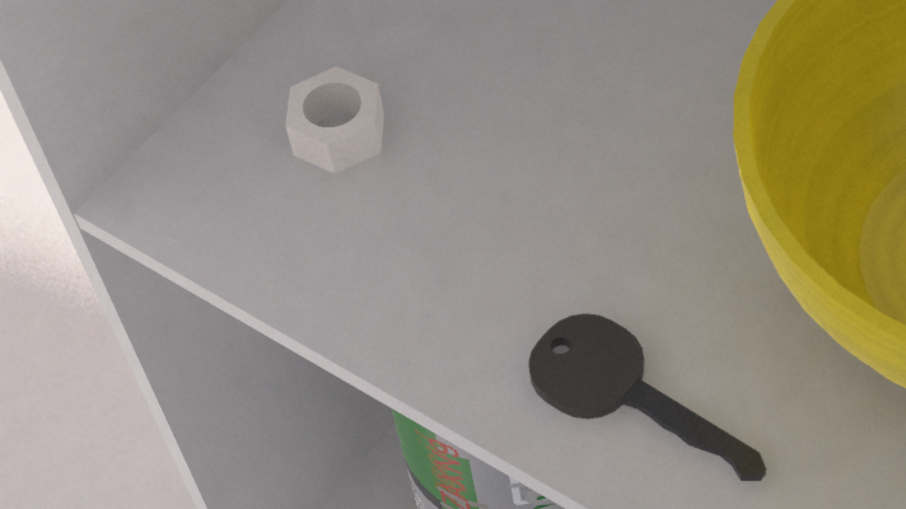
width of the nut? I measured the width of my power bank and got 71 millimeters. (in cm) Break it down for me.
Depth ~ 39.1 cm
Endpoints: (290, 140), (380, 99)
Size in the image = sqrt((380 - 290)**2 + (140 - 99)**2) = 99 px
Focal length ~ 1820 px
Real size = depth * size in the image / focal length = 39.1 * 99 / 1820 = 2.1 cm
